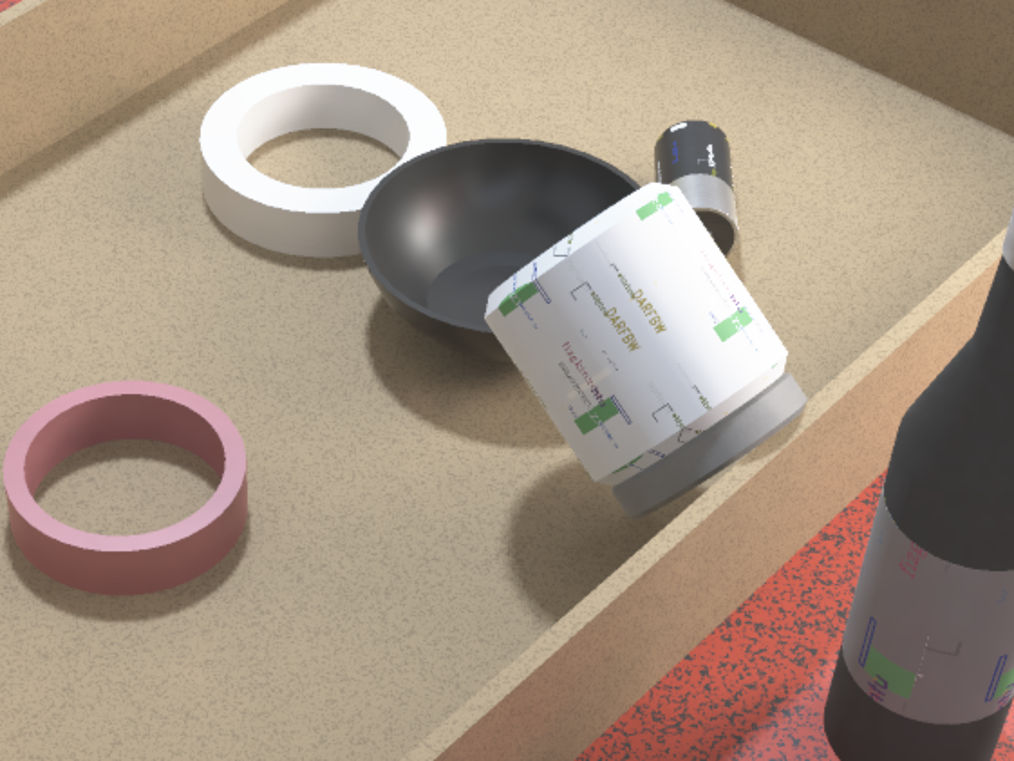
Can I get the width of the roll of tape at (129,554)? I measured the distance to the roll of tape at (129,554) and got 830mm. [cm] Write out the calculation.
Distance = 83.0 cm (your figure)
Edge pixels: (6, 488), (246, 488)
Size in the image = 246 - 6 = 240 px
Focal length ≈ 2230 px
Actual size = distance · size in the image / focal length = 83.0 · 240 / 2230 = 8.9 cm
